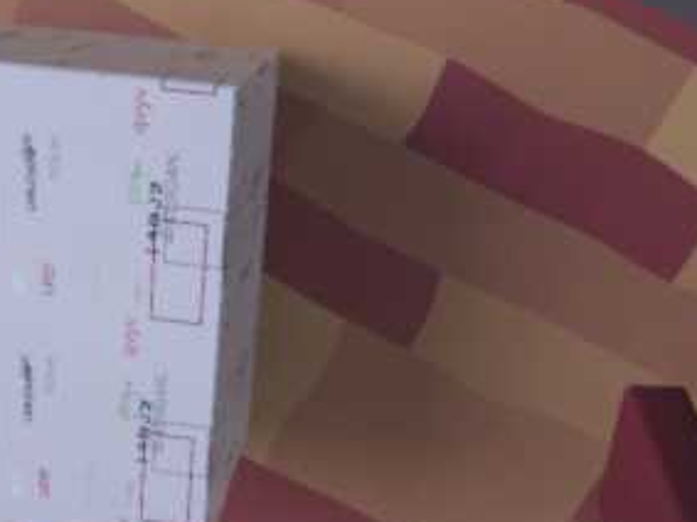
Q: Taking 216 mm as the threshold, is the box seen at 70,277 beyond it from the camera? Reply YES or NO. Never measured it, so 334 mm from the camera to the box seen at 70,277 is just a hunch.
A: YES
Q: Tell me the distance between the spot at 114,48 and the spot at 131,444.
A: 107 mm
